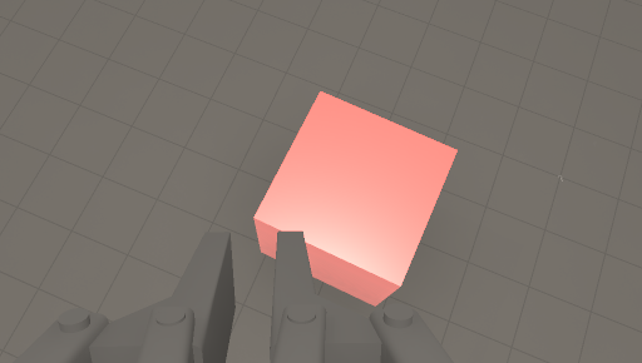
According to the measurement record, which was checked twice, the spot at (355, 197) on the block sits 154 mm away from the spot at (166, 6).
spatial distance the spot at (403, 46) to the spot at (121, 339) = 216 mm
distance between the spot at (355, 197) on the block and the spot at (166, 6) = 154 mm
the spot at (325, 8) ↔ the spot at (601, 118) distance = 143 mm
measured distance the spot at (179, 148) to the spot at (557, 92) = 181 mm
